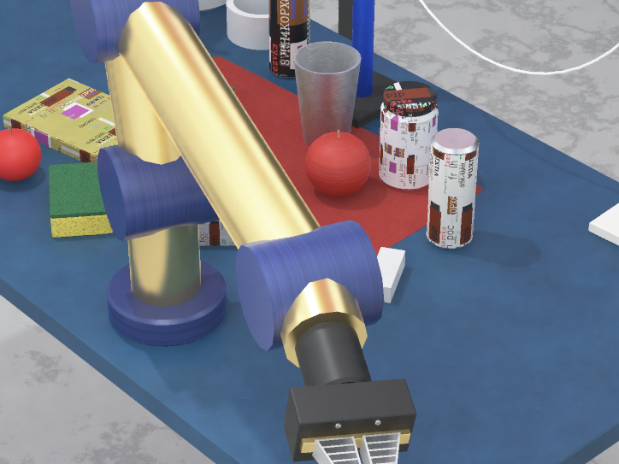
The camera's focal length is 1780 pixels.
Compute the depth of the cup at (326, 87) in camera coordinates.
2.13 meters

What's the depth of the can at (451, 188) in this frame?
1.97 meters

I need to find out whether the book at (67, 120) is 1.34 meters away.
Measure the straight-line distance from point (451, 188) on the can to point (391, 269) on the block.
0.11 meters

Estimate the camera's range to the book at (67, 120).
2.21 meters

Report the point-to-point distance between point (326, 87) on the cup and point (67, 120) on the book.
0.33 meters

